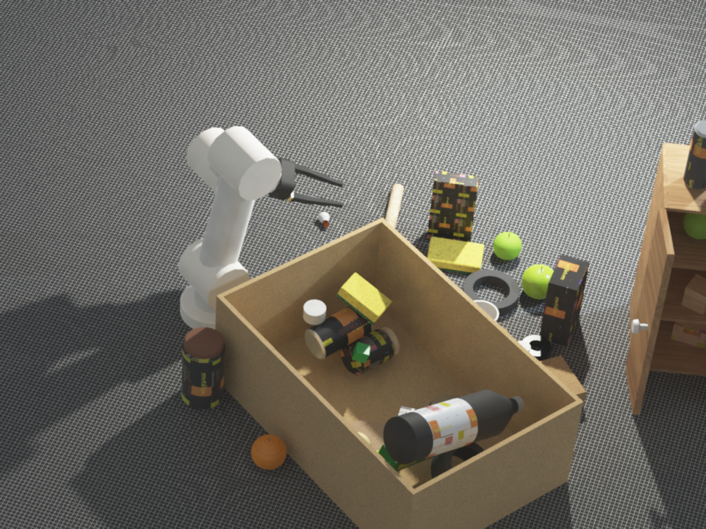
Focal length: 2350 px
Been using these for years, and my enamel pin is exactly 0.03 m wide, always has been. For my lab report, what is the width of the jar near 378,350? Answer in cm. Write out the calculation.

Depth ~ 459.9 cm
Endpoints: (363, 337), (377, 364)
Size in pixels = sqrt((377 - 363)**2 + (364 - 337)**2) = 30 px
Actual size = depth * size in pixels / focal length = 459.9 * 30 / 2350 = 5.9 cm
